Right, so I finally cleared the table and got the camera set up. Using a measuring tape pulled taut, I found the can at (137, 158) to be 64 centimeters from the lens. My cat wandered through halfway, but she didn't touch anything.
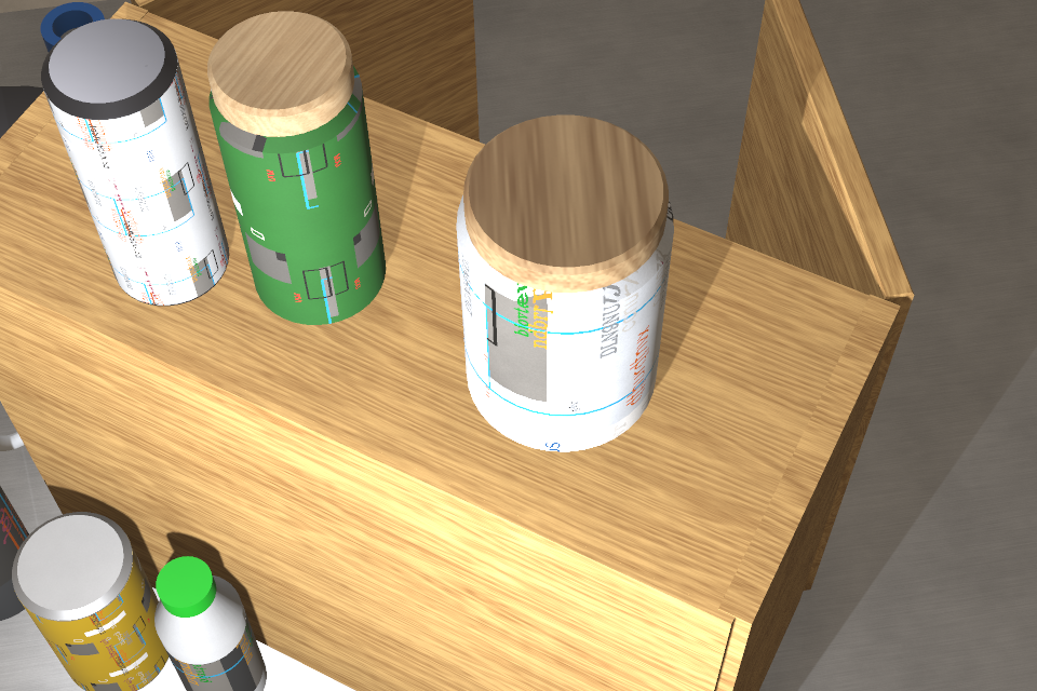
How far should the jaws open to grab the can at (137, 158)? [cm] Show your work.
Distance ≈ 64.0 cm (given)
Edges: (79, 182), (200, 142)
Apparent size = √((200 - 79)² + (182 - 142)²) = 127 px
Focal length ≈ 1560 px
True size = distance × apparent size / focal length = 64.0 × 127 / 1560 = 5.2 cm
